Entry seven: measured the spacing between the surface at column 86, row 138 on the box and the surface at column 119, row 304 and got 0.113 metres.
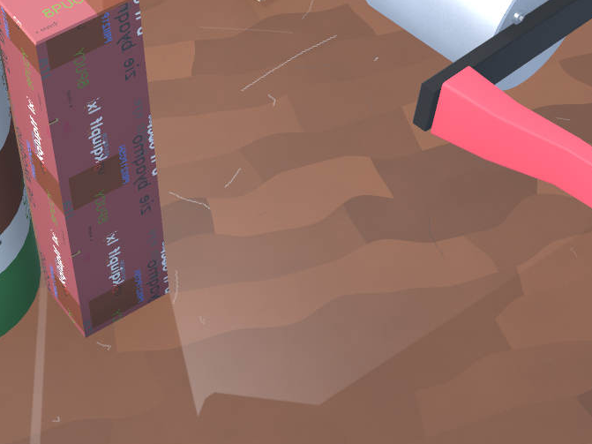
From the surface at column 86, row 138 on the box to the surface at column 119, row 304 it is 0.113 metres.
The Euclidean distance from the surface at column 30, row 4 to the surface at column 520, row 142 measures 0.221 metres.
